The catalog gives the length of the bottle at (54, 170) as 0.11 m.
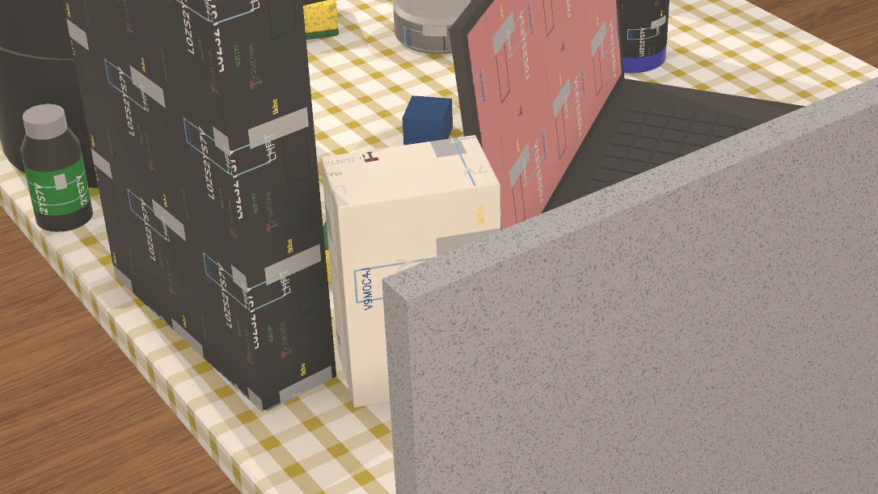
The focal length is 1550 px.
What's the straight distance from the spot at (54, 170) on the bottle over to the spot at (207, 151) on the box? about 0.319 m
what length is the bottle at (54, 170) 0.11 m
